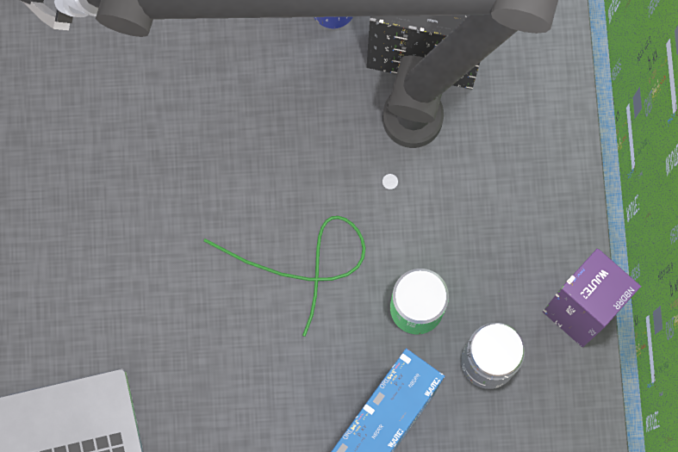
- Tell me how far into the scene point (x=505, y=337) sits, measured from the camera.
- 2.25 m
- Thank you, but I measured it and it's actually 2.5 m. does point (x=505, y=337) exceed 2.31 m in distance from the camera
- yes
